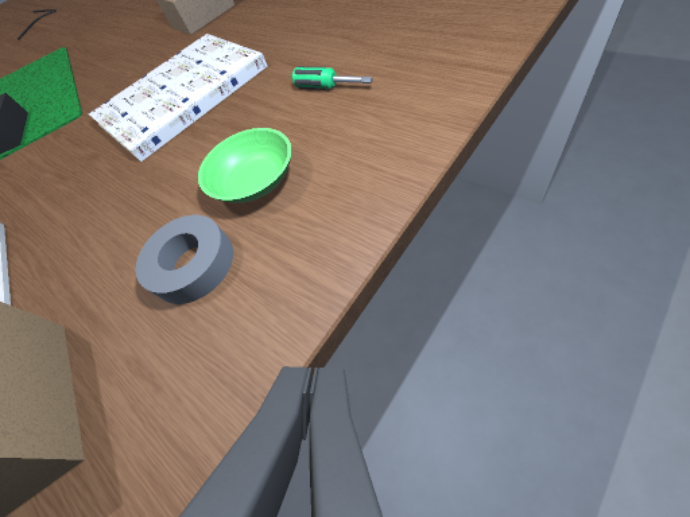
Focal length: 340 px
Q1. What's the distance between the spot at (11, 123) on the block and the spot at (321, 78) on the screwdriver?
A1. approximately 0.402m

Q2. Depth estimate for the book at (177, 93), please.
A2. approximately 0.381m

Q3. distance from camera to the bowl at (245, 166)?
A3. approximately 0.307m

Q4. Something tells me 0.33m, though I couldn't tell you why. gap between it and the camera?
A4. approximately 0.307m

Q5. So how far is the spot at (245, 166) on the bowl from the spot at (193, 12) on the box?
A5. approximately 0.337m

